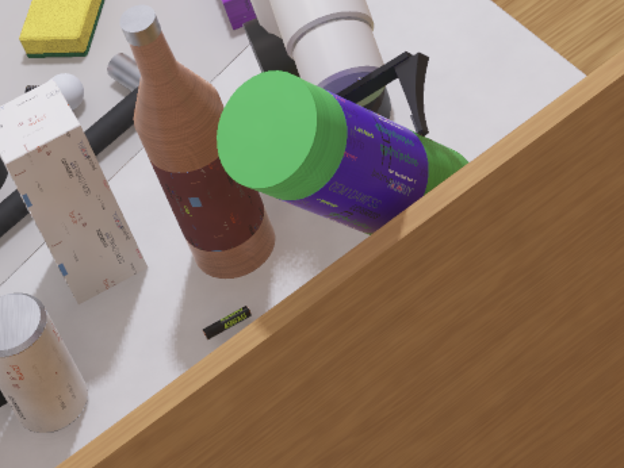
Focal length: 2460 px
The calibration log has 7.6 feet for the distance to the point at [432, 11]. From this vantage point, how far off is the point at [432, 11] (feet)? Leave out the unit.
7.6
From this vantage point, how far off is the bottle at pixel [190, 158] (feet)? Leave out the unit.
6.7
